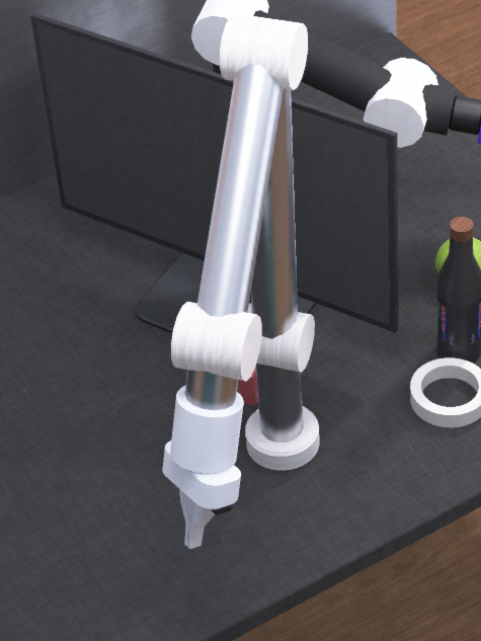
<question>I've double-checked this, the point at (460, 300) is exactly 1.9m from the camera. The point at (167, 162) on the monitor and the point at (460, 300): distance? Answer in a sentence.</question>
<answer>It comes to 0.32m.</answer>
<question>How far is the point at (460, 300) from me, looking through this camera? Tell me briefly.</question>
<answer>1.9m, as you mentioned.</answer>
